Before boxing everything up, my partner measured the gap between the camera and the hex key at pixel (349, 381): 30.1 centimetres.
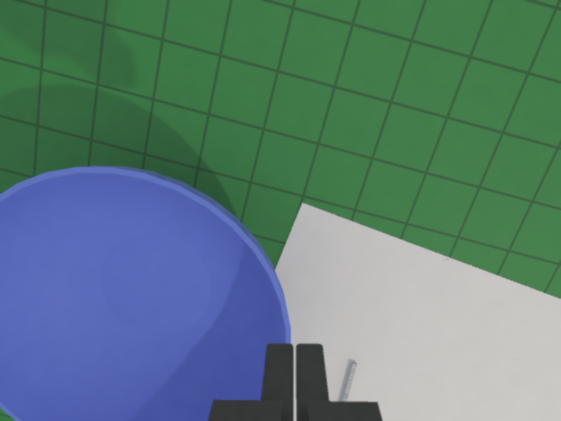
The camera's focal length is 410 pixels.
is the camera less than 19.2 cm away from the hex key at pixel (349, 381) no
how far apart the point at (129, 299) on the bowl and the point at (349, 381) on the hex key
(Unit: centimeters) 17.2 cm
